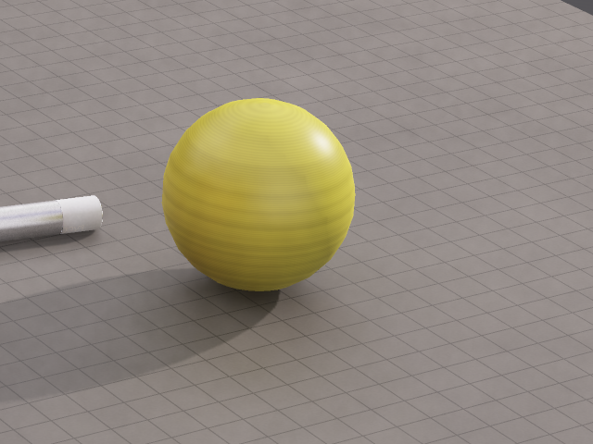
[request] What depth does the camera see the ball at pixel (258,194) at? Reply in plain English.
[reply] The z-distance from the camera to the ball at pixel (258,194) is 87.1 cm.
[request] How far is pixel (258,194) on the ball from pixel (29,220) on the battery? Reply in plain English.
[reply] Pixel (258,194) on the ball and pixel (29,220) on the battery are 8.6 cm apart.
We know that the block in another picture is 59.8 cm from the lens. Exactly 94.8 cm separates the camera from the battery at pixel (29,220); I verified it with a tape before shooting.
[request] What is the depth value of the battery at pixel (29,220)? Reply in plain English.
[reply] The camera depth at the battery at pixel (29,220) is 94.8 cm.
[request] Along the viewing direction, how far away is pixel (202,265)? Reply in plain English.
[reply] Seen from the camera, pixel (202,265) lies at a depth of 91.4 cm.
